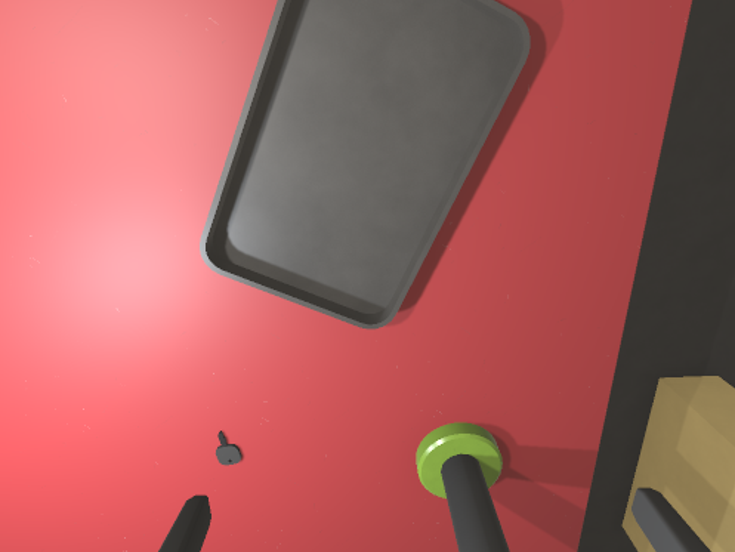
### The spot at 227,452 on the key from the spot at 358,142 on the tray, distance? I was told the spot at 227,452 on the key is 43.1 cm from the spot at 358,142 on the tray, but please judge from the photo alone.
approximately 34.3 cm

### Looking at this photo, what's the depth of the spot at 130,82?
approximately 34.7 cm

